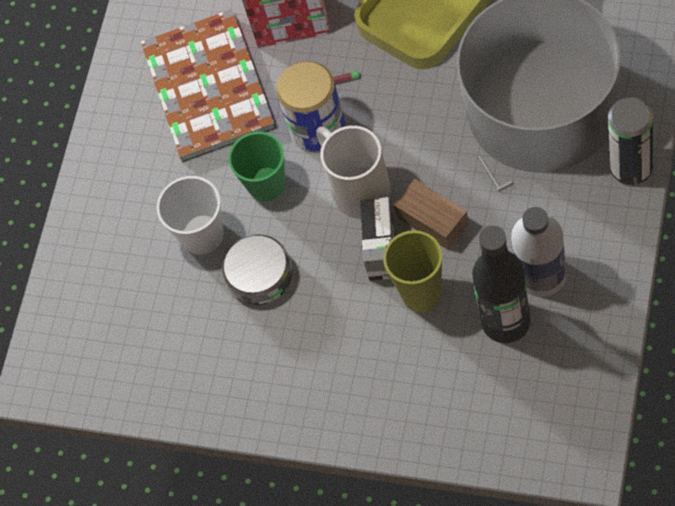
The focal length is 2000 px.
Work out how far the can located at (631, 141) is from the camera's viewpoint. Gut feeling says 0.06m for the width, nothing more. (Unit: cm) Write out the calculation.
Real size ~ 5.1 cm
Edges: (609, 141), (652, 141)
Size in the image = 652 - 609 = 43 px
Depth = focal length * real size / size in the image = 2000 * 5.1 / 43 = 237.2 cm
